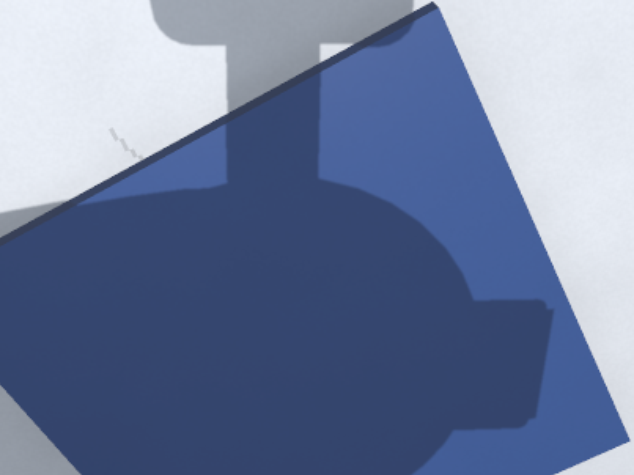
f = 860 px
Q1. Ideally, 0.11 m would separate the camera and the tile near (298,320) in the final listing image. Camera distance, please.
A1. The tile near (298,320) sits about 0.159 m away.

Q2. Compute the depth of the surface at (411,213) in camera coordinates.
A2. I'd estimate 0.151 m.

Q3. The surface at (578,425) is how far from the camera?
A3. 0.176 m, roughly.

